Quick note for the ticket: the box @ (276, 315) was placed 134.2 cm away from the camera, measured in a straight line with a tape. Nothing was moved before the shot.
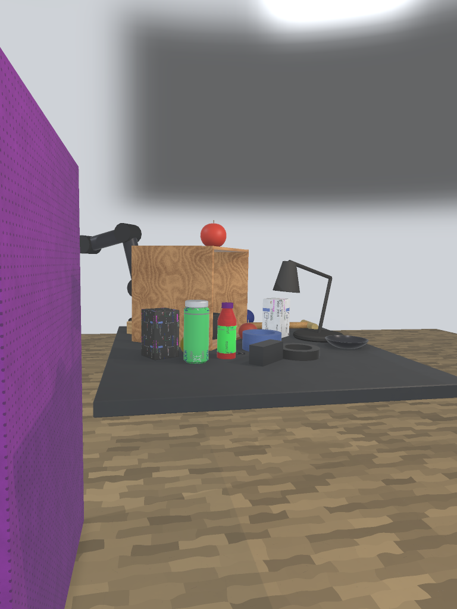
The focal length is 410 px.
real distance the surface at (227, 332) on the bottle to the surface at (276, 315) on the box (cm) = 35
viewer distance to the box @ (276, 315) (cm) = 134.2
